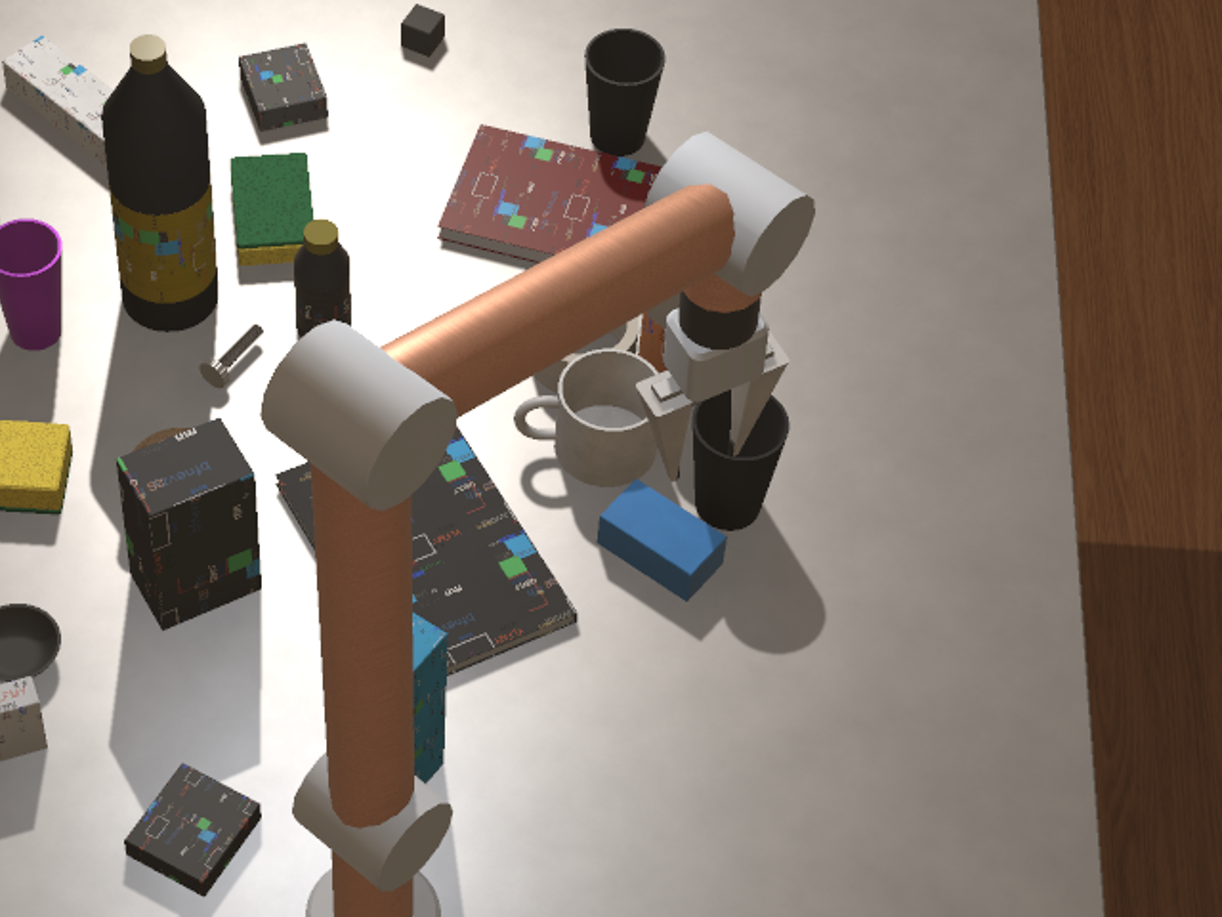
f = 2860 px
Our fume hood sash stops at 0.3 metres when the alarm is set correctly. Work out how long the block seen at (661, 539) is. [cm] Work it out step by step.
Distance ≈ 239.0 cm
Opposite edges: (609, 506), (713, 573)
Size in pixels = √((713 - 609)² + (573 - 506)²) = 124 px
Physical size = distance · size in pixels / focal length = 239.0 · 124 / 2860 = 10.4 cm
